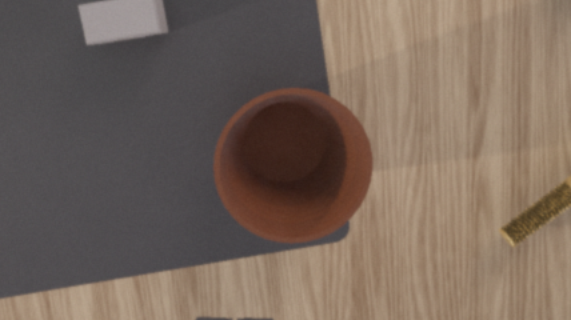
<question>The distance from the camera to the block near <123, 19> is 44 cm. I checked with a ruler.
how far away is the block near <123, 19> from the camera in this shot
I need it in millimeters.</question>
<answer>440 mm</answer>
